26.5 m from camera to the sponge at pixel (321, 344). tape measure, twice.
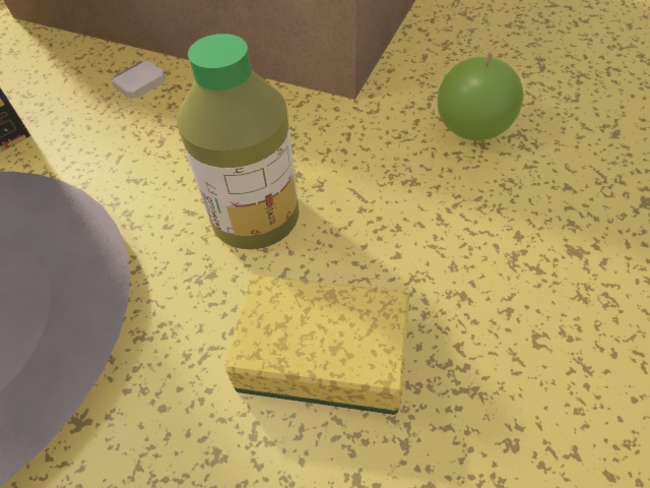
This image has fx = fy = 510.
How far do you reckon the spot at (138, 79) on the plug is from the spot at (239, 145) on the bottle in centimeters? I get 22.7 cm.
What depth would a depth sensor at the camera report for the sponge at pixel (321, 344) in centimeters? 26.5 m can't be right. It looks like about 26.5 cm.
